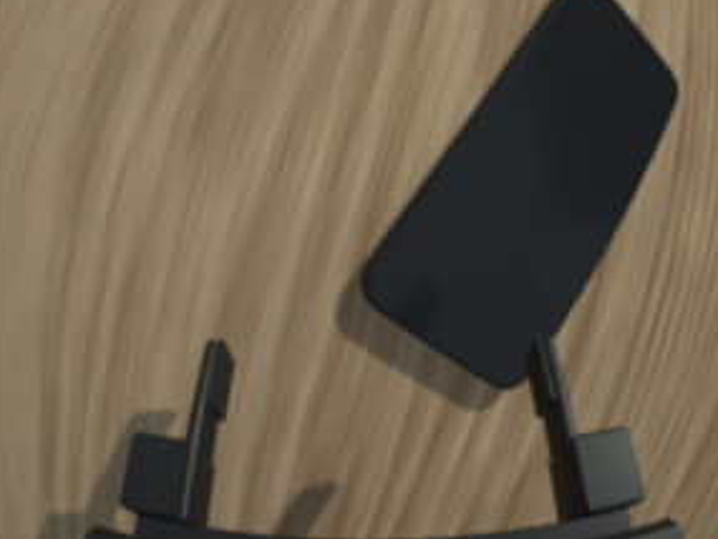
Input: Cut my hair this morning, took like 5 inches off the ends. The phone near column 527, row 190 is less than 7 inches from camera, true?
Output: yes
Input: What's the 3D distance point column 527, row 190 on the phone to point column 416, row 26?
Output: 3 inches
